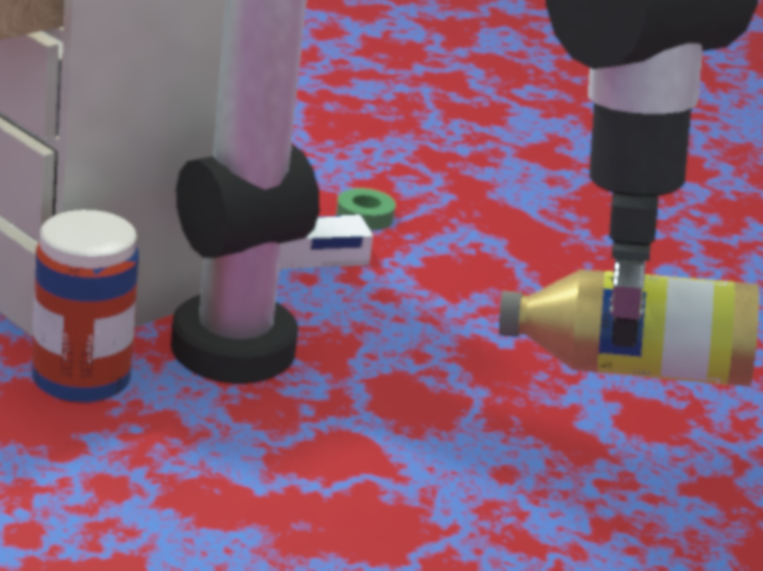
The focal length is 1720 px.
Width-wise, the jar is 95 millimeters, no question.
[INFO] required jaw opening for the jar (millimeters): 95
